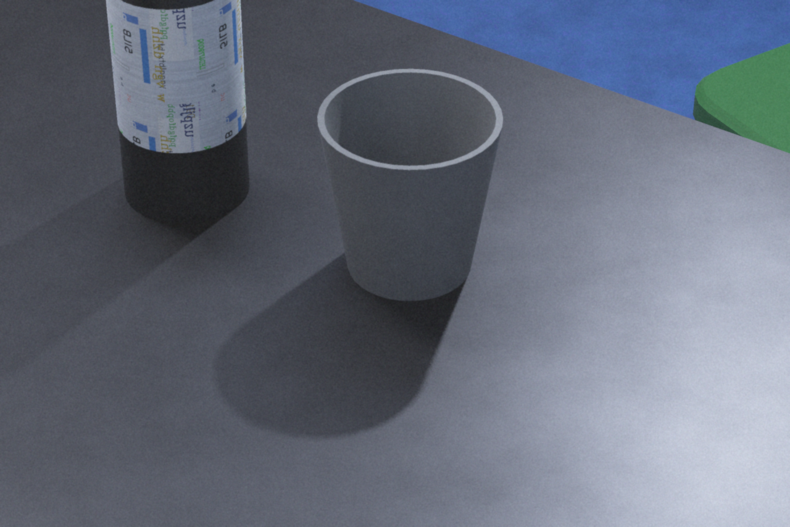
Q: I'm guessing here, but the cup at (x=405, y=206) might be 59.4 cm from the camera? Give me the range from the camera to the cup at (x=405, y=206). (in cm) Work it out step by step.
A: True size ≈ 7.1 cm
Endpoints: (334, 200), (492, 166)
Size in the image = √((492 − 334)² + (200 − 166)²) = 162 px
Focal length ≈ 2060 px
Depth = focal length × true size ÷ size in the image = 2060 × 7.1 ÷ 162 = 90.3 cm
